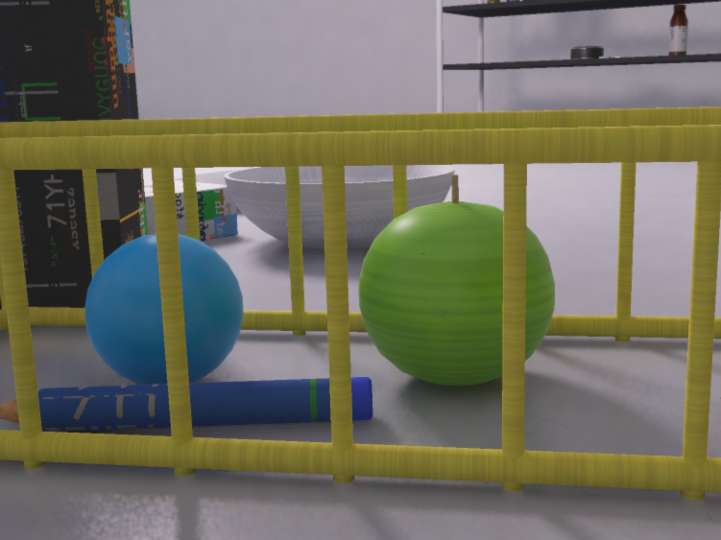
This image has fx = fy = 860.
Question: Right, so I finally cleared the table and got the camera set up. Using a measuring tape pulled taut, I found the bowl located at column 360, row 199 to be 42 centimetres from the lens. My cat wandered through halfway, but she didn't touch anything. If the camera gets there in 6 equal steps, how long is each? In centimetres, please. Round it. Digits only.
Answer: 7

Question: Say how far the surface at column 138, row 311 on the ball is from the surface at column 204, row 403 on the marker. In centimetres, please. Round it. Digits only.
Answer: 3

